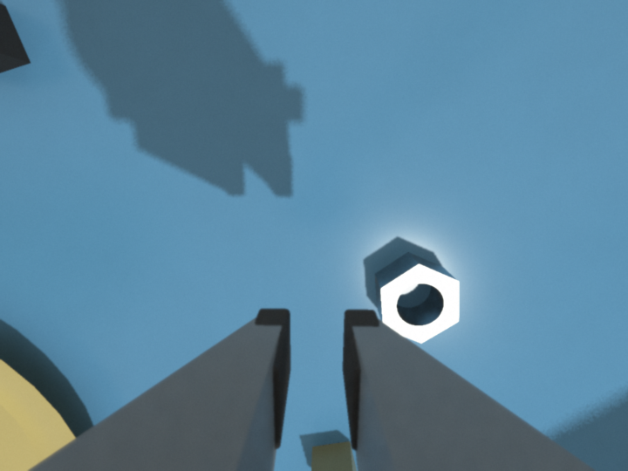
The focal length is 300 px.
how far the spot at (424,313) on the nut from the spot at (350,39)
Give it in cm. 14.5
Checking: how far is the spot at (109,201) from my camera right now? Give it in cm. 16.8
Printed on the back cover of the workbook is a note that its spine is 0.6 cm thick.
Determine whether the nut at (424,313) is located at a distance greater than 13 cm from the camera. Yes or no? Yes.
